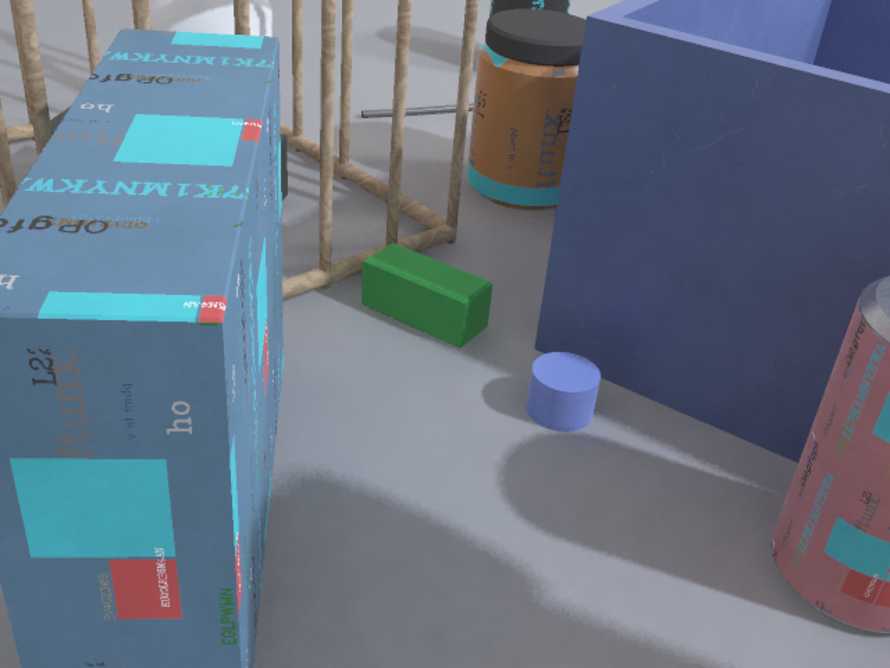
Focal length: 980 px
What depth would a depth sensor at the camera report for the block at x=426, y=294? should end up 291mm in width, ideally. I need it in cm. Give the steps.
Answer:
Real size ≈ 3.6 cm
Endpoints: (412, 327), (438, 262)
Size in pixels = √((438 - 412)² + (327 - 262)²) = 70 px
Distance = focal length × real size / size in pixels = 980 × 3.6 / 70 = 50.4 cm
